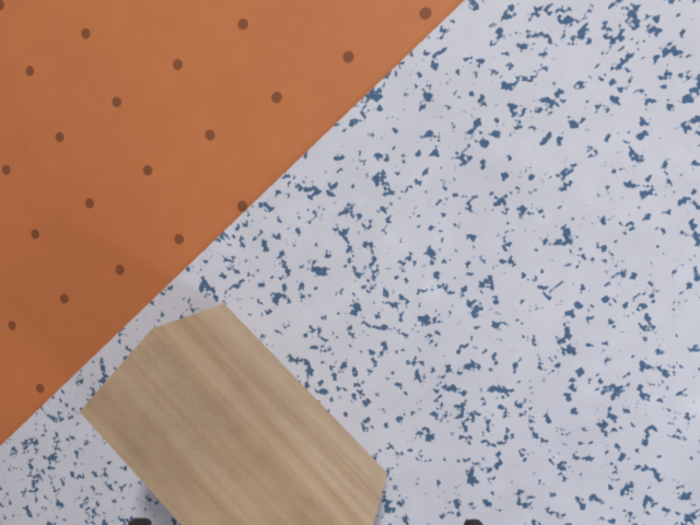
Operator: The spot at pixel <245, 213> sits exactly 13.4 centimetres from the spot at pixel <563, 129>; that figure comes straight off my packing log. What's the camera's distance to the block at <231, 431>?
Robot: That's 17.1 centimetres.
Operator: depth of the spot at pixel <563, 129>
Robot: It's 19.3 centimetres away.
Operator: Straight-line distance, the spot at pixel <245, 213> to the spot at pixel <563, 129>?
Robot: I get 13.4 centimetres.
